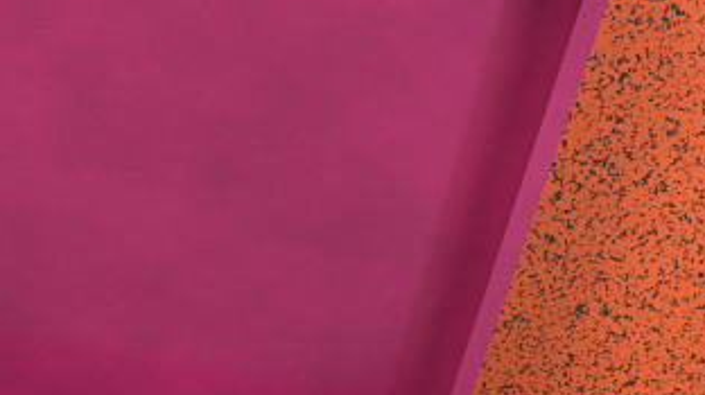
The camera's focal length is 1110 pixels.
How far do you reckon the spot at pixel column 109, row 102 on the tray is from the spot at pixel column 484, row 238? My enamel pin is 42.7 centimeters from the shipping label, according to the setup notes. 12.2 centimeters
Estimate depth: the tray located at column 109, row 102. 33.5 centimeters
